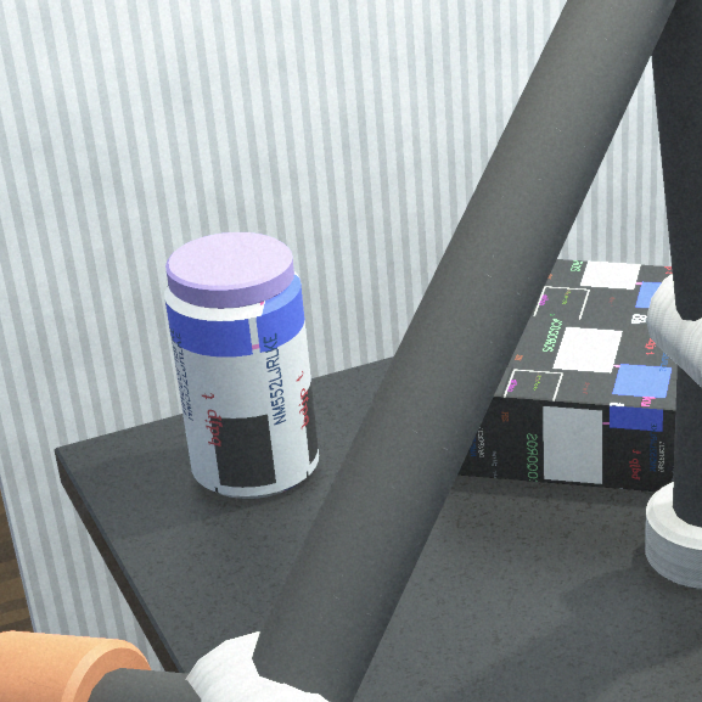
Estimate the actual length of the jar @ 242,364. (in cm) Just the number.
15.9
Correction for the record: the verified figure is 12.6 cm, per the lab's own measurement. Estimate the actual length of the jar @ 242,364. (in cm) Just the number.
12.6
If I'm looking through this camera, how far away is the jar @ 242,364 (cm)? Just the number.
77.1
